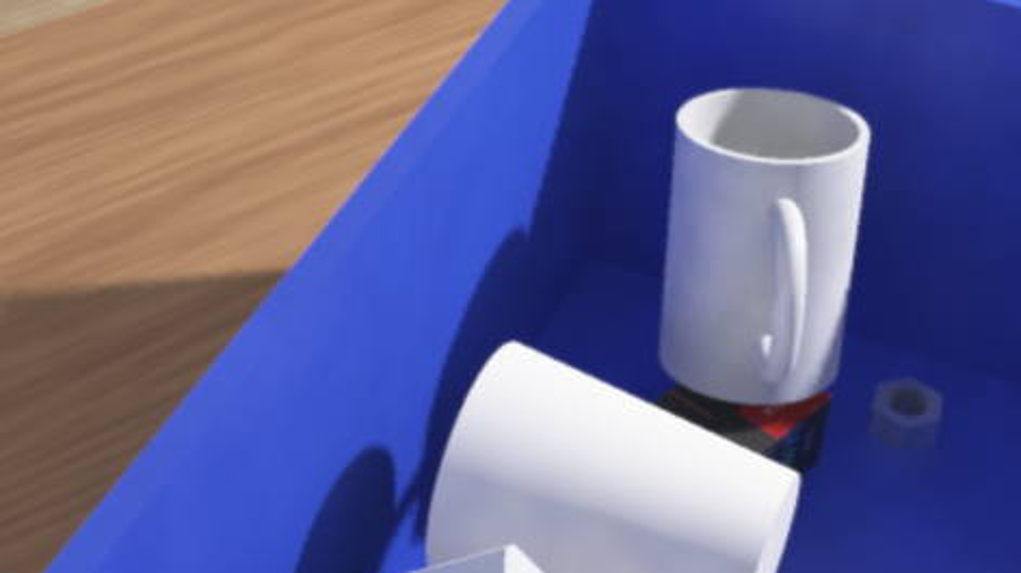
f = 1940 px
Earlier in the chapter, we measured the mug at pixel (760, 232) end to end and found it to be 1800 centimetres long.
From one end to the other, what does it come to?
Roughly 11.4 centimetres. The 1800 centimetres figure must have the wrong number or unit.
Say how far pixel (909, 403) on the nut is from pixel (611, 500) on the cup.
Approximately 21.9 centimetres.
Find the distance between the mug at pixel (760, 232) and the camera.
Maybe 66.4 centimetres.
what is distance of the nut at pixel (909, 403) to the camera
It's 76.7 centimetres away.
